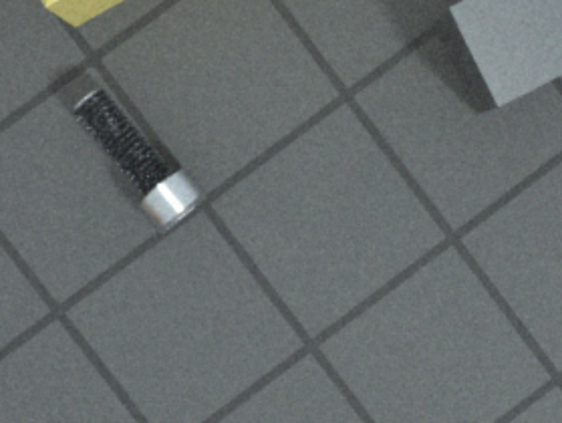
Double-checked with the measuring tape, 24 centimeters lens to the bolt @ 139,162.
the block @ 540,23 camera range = 22.1 centimeters.
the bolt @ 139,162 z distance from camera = 24 centimeters.
